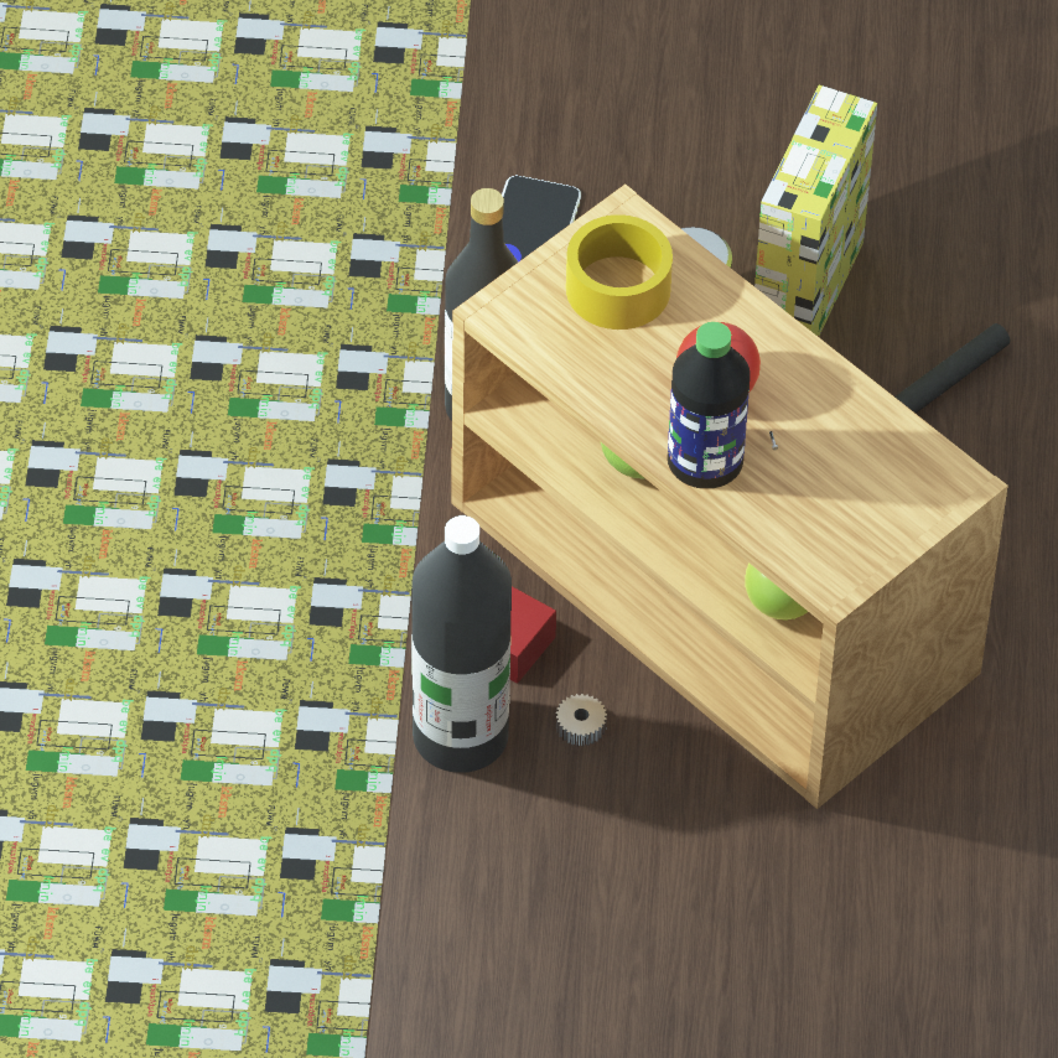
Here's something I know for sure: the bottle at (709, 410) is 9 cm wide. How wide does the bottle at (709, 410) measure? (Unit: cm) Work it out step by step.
Physical size = 9.0 cm, as given
No estimate is needed, so the answer is 9.0 cm.
